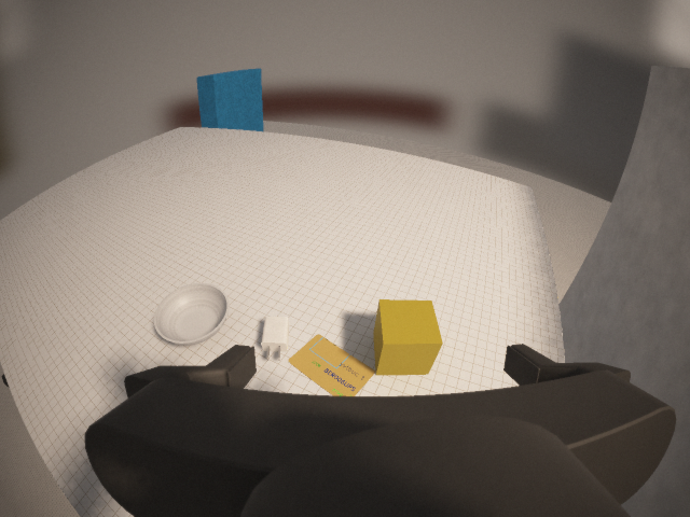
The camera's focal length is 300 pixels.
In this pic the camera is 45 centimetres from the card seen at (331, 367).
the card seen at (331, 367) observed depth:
45 centimetres.
